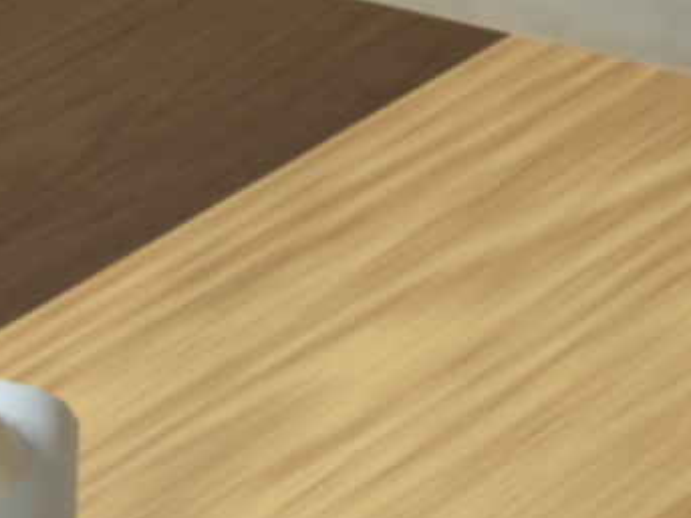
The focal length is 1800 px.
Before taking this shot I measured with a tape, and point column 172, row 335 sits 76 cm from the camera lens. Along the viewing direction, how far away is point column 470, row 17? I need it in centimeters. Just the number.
44.8

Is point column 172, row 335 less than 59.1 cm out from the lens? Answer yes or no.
No

